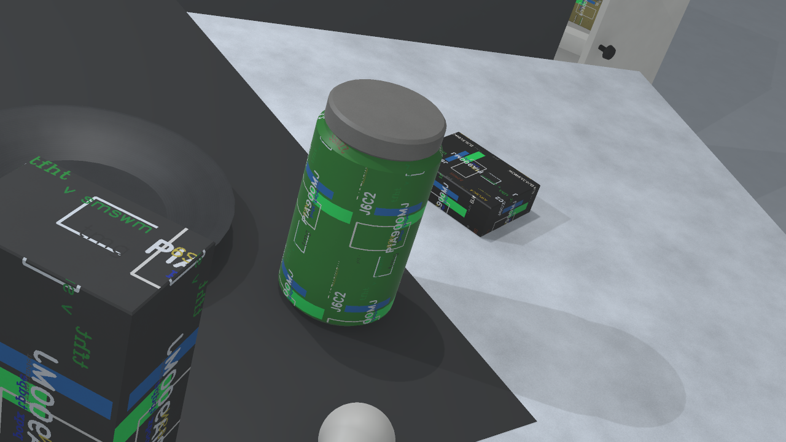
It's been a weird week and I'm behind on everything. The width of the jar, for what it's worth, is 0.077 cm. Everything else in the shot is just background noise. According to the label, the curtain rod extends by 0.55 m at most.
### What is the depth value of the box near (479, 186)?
0.78 m

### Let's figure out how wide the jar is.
It looks closer to 0.077 m, so I'd double-check that 0.077 cm.

